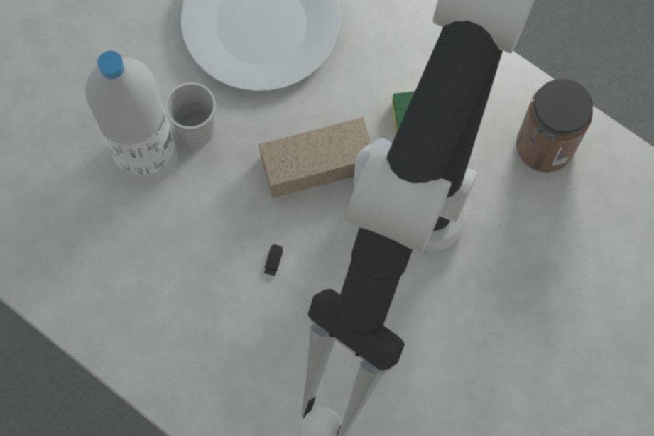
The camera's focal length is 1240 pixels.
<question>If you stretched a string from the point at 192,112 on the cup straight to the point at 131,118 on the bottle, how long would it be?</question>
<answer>244 millimetres</answer>
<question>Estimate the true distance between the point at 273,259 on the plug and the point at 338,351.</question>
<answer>155 millimetres</answer>
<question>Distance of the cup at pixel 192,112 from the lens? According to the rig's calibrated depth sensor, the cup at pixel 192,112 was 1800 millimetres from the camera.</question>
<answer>1800 millimetres</answer>
